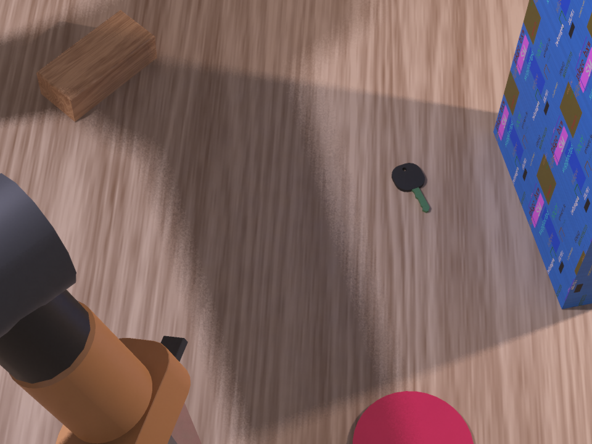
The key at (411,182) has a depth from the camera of 1145 mm.
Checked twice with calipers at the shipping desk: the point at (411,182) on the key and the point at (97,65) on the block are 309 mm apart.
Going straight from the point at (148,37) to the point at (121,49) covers 29 mm.
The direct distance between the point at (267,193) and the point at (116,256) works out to 148 mm.
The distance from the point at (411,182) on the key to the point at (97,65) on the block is 309 mm.
